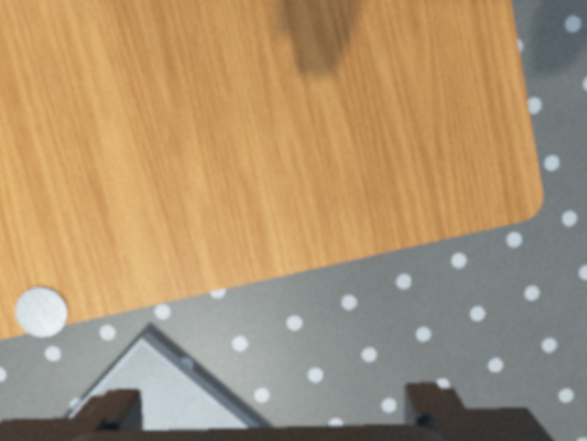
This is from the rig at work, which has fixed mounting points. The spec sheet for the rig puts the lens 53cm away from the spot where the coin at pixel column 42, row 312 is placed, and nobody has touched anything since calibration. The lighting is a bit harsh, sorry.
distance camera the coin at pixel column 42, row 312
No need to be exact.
53cm
